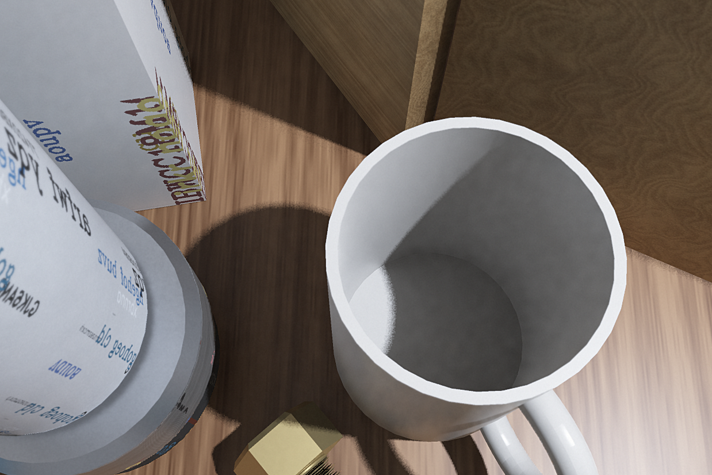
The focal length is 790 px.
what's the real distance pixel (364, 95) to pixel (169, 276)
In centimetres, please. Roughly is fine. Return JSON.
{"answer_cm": 12}
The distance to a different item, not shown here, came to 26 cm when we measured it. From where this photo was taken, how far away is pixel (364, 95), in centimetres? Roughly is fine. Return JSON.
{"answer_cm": 31}
